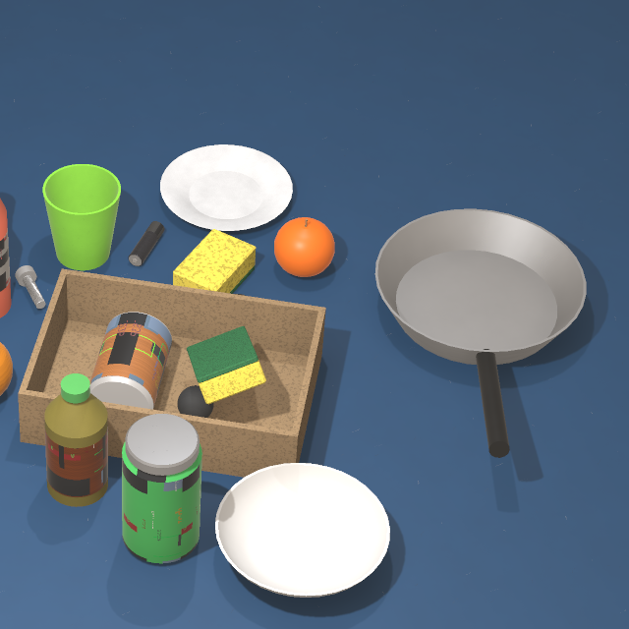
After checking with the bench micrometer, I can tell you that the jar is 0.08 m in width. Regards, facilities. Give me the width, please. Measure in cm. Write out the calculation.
Actual span ≈ 8.0 cm (your figure)
So the width is 8.0 cm.
